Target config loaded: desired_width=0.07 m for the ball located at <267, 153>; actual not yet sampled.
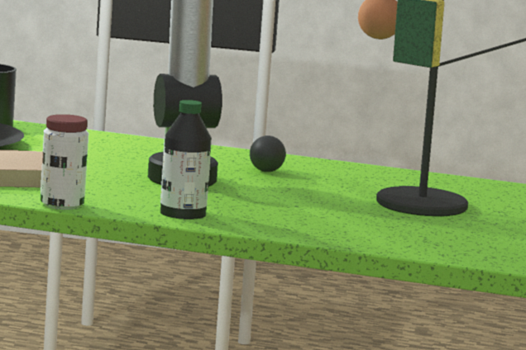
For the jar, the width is 0.06 m.
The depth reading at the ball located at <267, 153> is 3.04 m.
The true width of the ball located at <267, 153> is 0.05 m.
